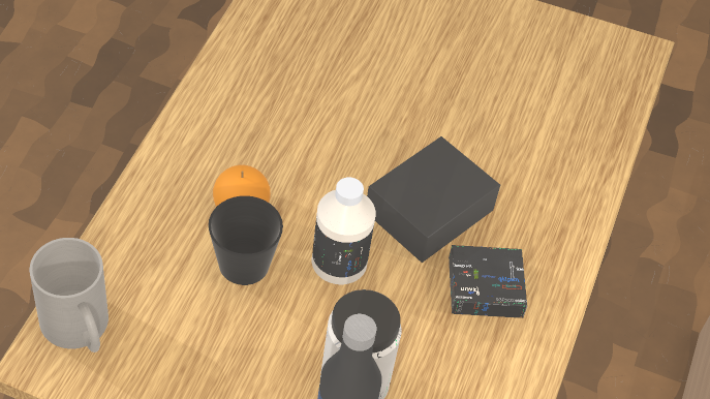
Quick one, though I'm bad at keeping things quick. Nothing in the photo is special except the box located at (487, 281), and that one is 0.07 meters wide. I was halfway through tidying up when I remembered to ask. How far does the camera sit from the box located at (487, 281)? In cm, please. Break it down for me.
Actual size ≈ 7.0 cm (given)
Edge pixels: (449, 279), (524, 283)
Size in pixels = √((524 − 449)² + (283 − 279)²) = 75 px
Focal length ≈ 1300 px
Depth = focal length × actual size / size in pixels = 1300 × 7.0 / 75 = 121.3 cm
